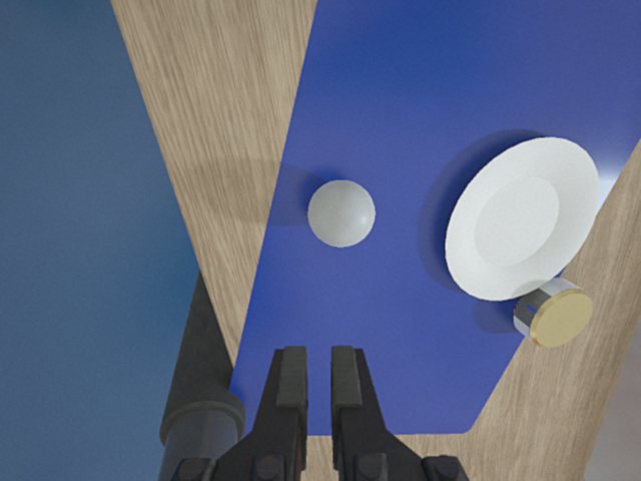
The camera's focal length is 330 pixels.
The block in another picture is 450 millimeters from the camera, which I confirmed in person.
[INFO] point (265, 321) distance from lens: 341 millimeters
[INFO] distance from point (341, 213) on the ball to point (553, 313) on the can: 304 millimeters
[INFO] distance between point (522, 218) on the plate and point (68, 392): 1528 millimeters
